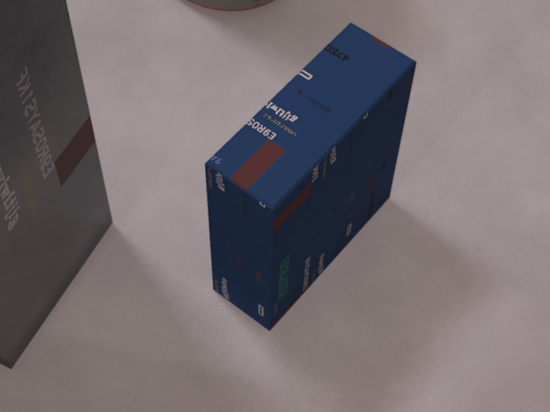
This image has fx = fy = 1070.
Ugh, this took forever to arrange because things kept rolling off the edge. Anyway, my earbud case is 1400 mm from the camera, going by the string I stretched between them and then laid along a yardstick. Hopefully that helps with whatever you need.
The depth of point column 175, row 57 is 469 mm.
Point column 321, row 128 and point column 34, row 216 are 99 mm apart.
